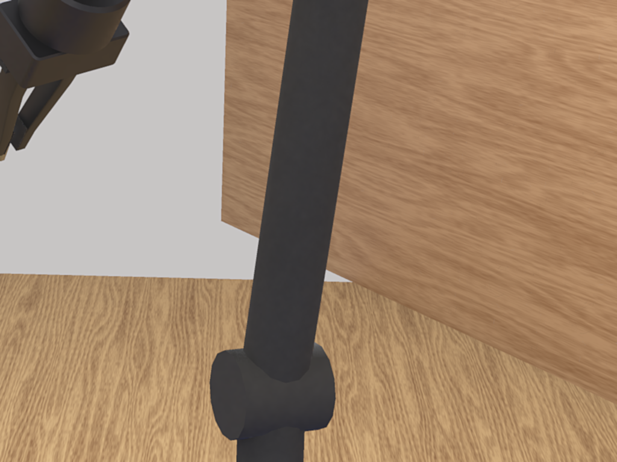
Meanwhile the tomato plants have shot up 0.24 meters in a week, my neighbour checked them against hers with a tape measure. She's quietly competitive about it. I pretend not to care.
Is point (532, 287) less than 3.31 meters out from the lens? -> nope
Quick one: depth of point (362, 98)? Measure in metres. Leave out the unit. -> 5.81
